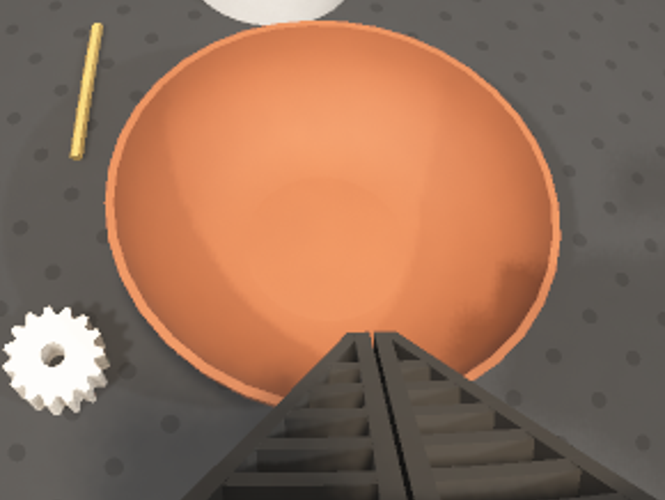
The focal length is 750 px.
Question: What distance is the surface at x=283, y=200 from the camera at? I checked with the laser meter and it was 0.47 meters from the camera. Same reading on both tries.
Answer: 0.47 meters.

